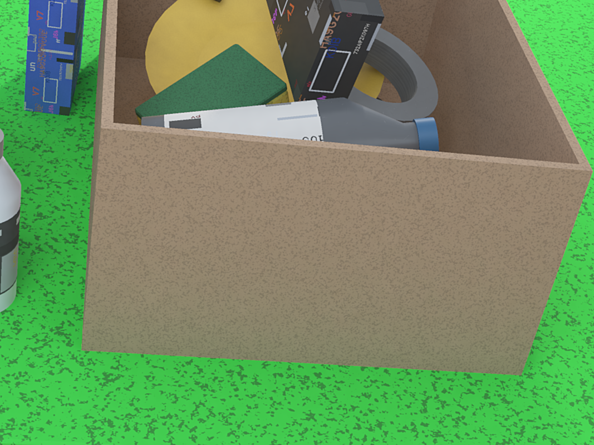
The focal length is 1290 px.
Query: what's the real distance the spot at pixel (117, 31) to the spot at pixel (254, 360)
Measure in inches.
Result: approximately 16 in
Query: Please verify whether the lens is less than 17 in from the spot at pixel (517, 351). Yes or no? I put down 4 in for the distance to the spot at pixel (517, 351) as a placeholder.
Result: no
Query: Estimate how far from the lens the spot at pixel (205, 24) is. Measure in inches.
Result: approximately 42 in
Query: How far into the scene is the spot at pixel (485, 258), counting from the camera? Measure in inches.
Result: approximately 32 in
